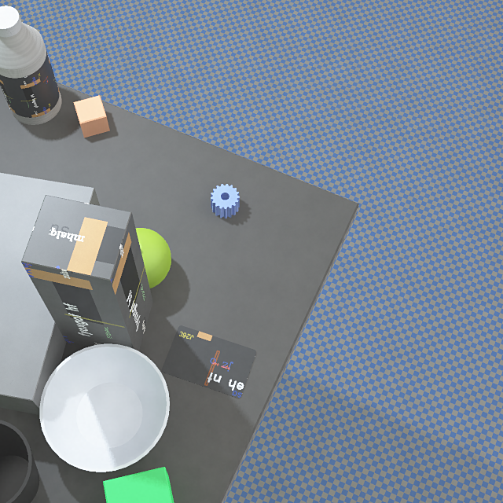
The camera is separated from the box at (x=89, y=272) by 675 mm.
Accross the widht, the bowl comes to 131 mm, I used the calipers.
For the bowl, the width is 131 mm.
